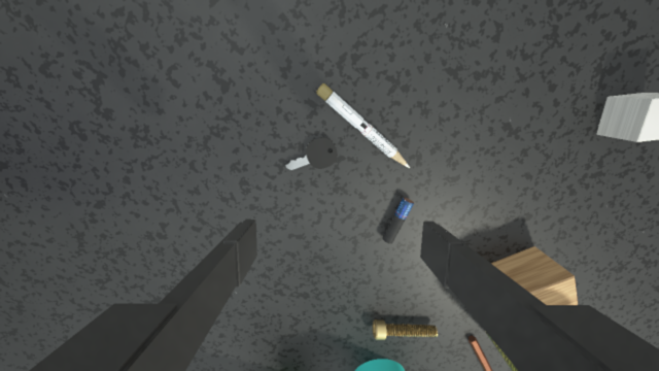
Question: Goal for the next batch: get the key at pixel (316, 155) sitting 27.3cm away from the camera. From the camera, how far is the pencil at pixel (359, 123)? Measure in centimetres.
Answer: Around 19.4cm.

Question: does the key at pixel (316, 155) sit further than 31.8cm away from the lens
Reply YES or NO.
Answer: NO.

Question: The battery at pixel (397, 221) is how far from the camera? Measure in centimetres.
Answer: Around 22.6cm.

